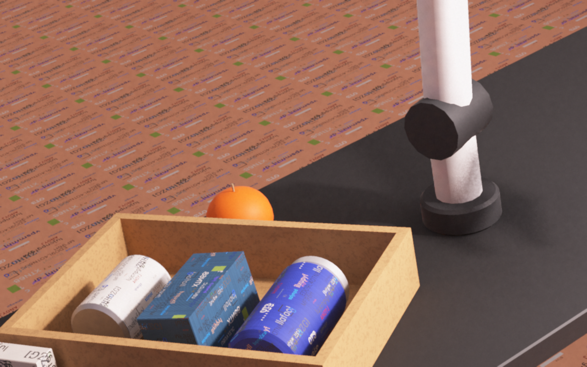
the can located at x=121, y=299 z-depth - 1.43 m
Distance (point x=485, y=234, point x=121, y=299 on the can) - 0.44 m
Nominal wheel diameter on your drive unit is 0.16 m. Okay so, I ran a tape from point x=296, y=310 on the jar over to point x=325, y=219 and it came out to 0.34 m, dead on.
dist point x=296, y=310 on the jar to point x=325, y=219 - 0.34 m
